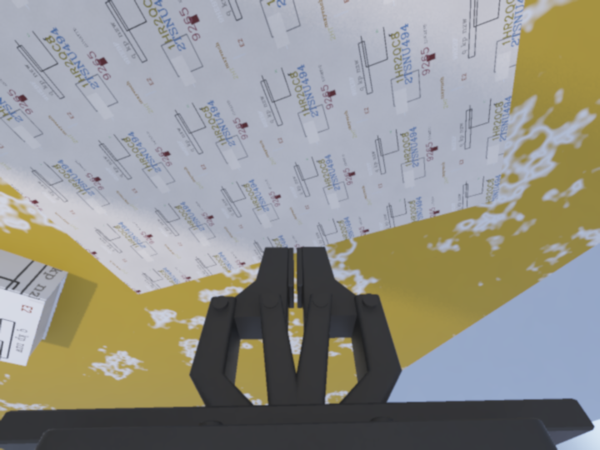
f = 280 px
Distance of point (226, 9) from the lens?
0.124 meters
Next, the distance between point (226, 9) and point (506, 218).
0.221 meters
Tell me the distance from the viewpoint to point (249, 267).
0.231 meters
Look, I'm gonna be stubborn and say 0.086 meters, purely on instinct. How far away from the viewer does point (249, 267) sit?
0.231 meters
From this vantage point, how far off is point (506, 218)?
0.205 meters
